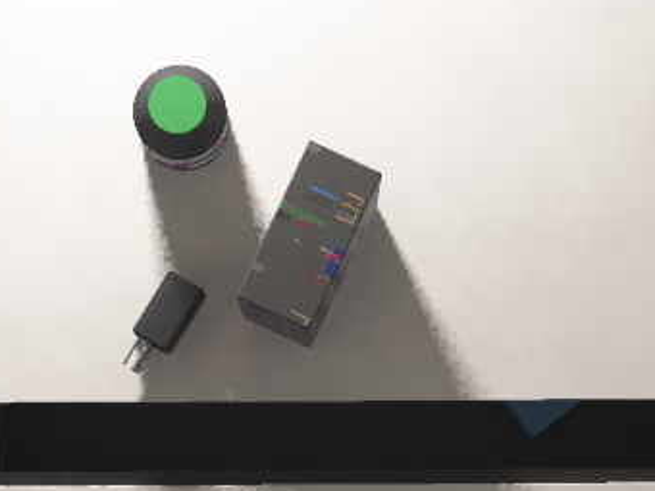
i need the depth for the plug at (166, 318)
It's roughly 2.18 metres from the lens.
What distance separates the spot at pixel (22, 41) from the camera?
I'd say 2.23 metres.
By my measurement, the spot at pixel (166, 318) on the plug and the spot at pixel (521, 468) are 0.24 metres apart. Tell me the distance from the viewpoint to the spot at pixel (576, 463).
That's 2.27 metres.
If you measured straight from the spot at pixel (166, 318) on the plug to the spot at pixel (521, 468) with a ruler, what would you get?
0.24 metres, going by the figure you gave.
